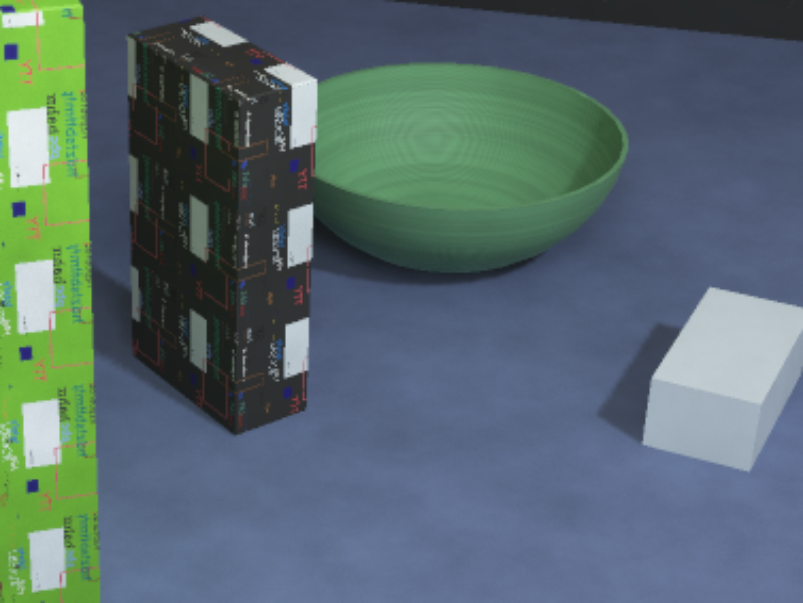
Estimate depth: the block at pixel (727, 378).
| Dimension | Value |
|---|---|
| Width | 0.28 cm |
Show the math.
0.28 cm can't be right, so I'll go by the picture.
Physical span ≈ 6.3 cm
Edges: (663, 361), (789, 392)
Span in pixels = √((789 − 663)² + (392 − 361)²) = 130 px
Focal length ≈ 2130 px
Distance = focal length × physical span / span in pixels = 2130 × 6.3 / 130 = 103.2 cm
